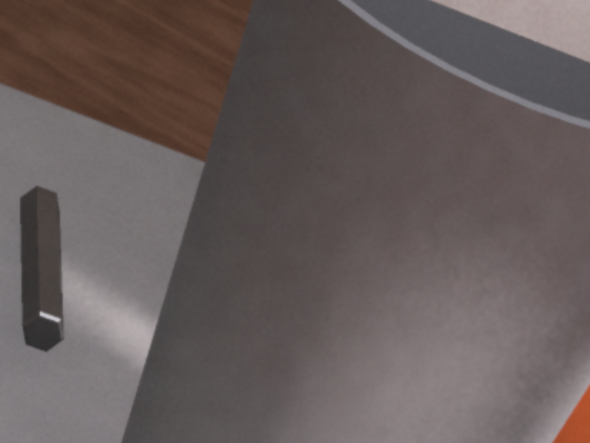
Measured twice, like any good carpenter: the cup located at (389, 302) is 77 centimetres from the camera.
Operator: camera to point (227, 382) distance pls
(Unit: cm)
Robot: 78 centimetres
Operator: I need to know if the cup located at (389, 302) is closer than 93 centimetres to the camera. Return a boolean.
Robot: True
